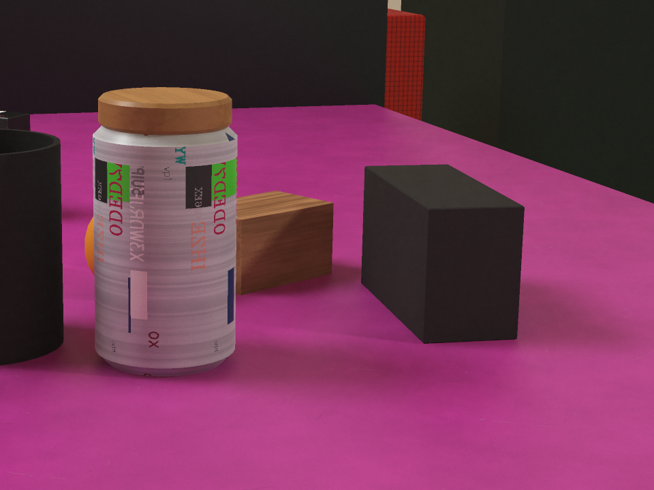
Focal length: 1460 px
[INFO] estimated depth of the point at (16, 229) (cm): 72.2
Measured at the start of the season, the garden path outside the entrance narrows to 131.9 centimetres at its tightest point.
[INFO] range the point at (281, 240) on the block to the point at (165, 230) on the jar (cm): 19.8
